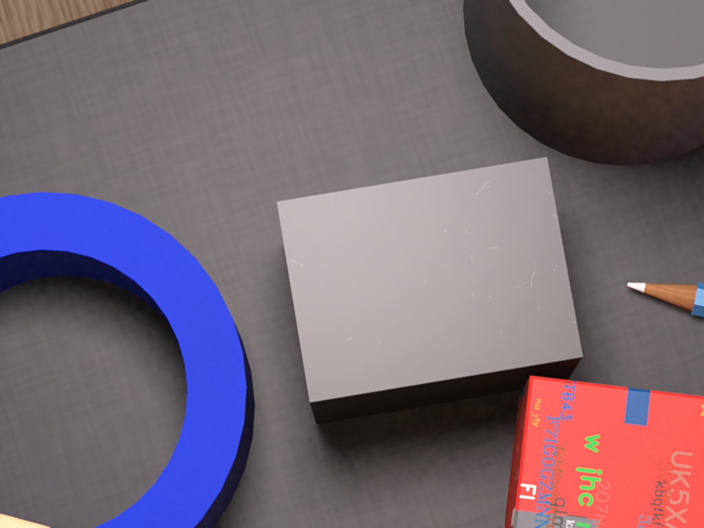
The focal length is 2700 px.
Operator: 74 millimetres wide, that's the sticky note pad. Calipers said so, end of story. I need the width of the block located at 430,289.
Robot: 71 millimetres.
